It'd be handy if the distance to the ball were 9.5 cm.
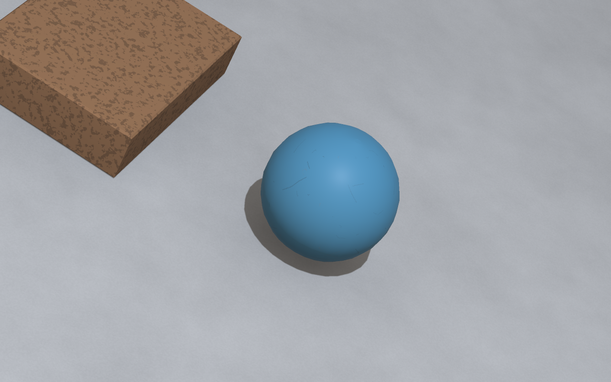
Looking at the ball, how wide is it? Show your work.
Distance from the camera: about 79.1 cm
Edge pixels: (260, 192), (399, 192)
Size in the image = 399 - 260 = 139 px
Focal length: about 1960 px
Actual size = distance from the camera * size in the image / focal length = 79.1 * 139 / 1960 = 5.6 cm
